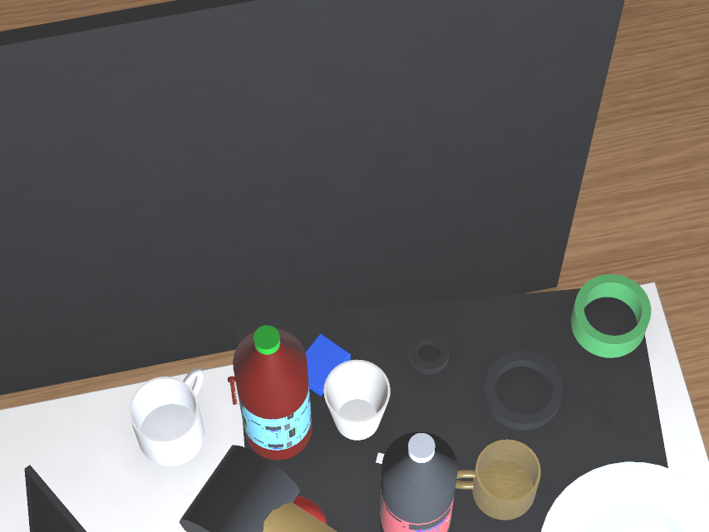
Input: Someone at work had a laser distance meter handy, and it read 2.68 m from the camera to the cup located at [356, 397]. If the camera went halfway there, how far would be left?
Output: Going by the figure you gave, it's 1.34 m.
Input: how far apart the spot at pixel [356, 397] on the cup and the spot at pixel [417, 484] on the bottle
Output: Straight line: 0.37 m.
